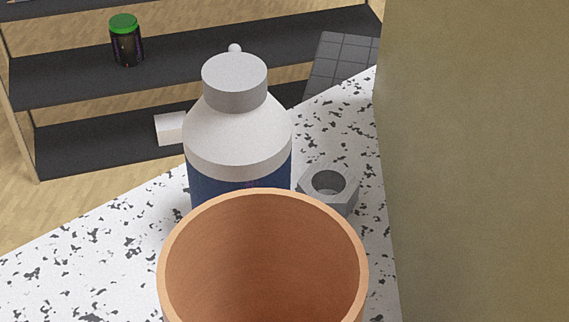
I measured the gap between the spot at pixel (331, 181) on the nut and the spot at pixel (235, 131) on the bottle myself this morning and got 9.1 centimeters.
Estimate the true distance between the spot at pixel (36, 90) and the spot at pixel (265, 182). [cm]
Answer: In the real scene, the spot at pixel (36, 90) and the spot at pixel (265, 182) are separated by 101 centimeters, point to point.
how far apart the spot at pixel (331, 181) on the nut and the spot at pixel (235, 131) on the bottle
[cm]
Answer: The Euclidean distance from the spot at pixel (331, 181) on the nut to the spot at pixel (235, 131) on the bottle measures 9.1 centimeters.
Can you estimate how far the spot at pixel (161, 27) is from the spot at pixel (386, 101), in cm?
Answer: The direct distance between the spot at pixel (386, 101) and the spot at pixel (161, 27) works out to 140 centimeters.
